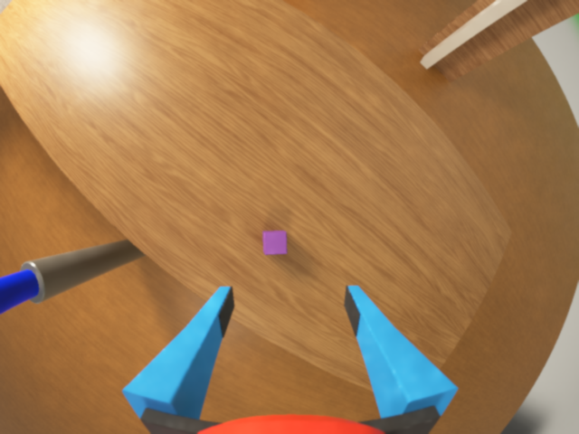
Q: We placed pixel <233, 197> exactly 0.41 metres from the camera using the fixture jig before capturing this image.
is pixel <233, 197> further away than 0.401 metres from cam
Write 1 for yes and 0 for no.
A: 1
